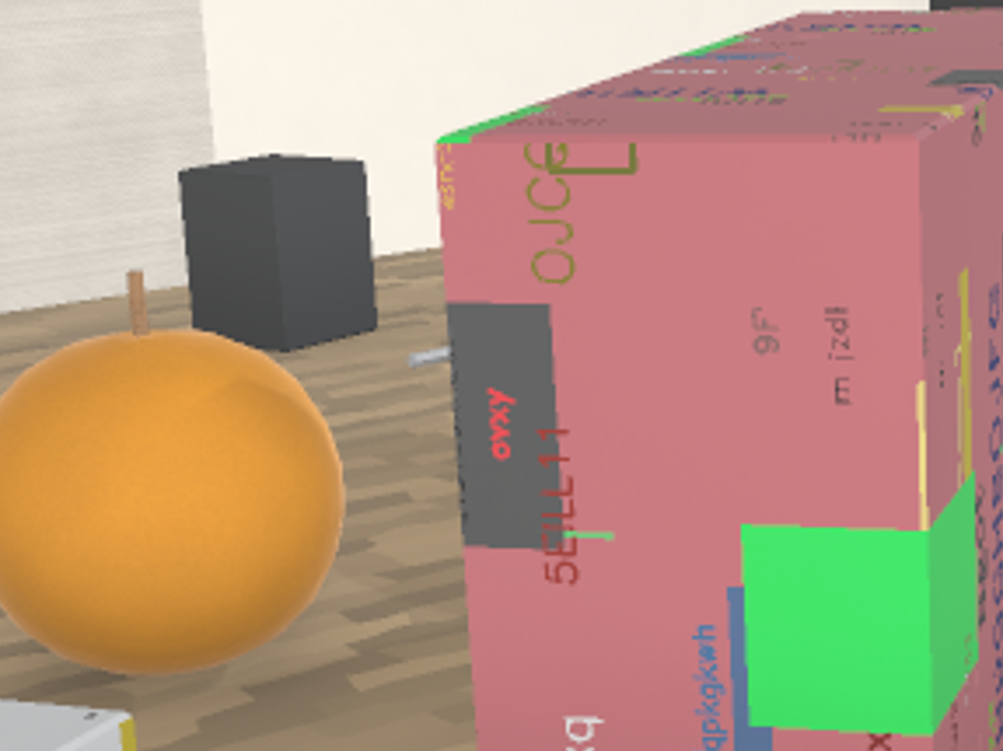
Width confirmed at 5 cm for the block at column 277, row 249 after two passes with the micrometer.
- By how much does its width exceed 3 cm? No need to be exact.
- That comes to 2 cm.
